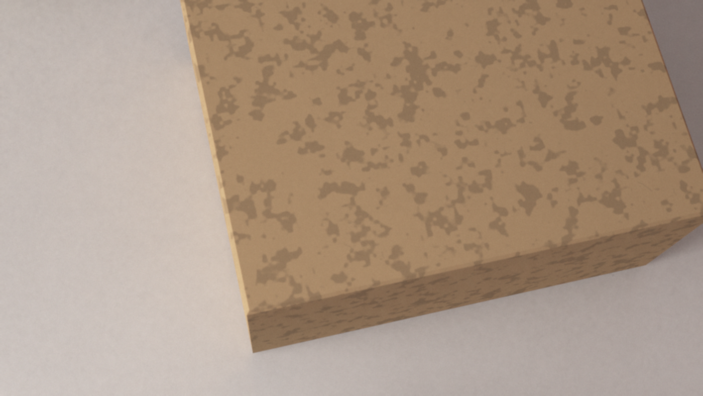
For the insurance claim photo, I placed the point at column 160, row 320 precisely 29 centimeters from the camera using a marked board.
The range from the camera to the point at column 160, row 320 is 29 centimeters.
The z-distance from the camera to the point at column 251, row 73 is 26 centimeters.
